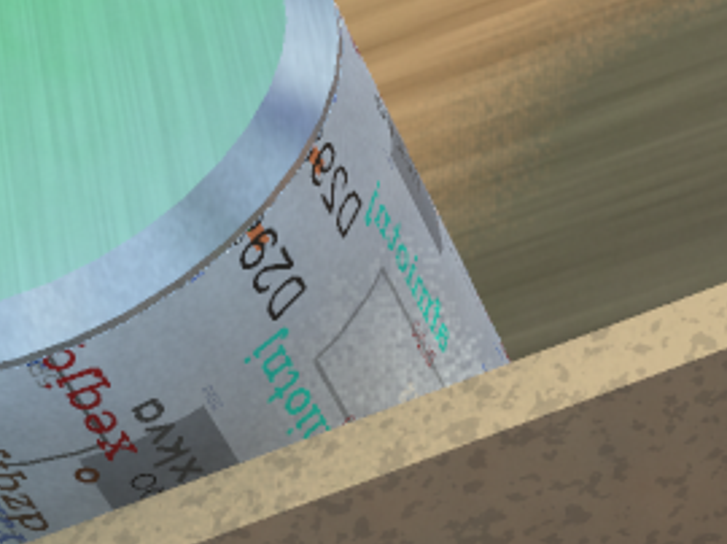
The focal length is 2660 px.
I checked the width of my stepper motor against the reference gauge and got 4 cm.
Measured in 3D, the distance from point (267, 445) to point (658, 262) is 15 cm.
